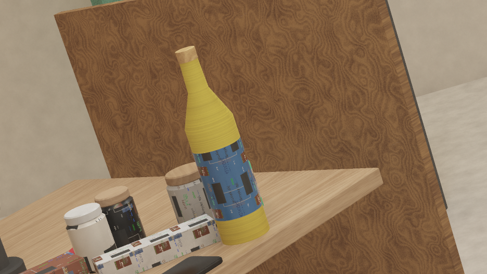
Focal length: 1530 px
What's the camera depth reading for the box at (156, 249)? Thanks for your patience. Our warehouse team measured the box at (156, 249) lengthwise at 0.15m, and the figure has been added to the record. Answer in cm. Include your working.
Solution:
True size = 15.0 cm, as given
Edge pixels: (96, 273), (215, 226)
Apparent size = √((215 − 96)² + (273 − 226)²) = 128 px
Distance = focal length × true size ÷ apparent size = 1530 × 15.0 ÷ 128 = 179.3 cm
